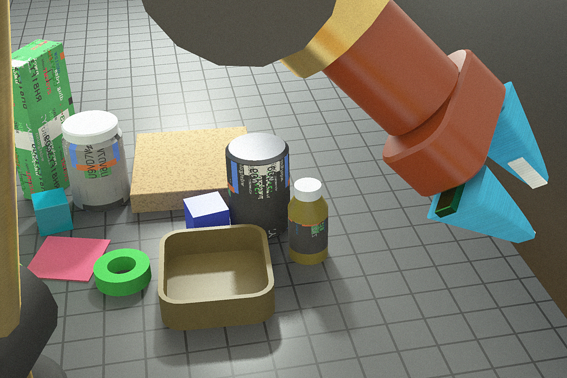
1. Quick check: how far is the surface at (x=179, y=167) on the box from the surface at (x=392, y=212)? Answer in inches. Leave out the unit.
11.2
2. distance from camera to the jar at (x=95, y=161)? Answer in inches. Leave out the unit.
38
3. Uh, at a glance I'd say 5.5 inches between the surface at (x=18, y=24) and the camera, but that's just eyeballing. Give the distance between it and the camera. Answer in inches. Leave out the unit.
63.2
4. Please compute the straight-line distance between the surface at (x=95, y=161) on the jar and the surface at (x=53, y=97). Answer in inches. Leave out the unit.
4.3
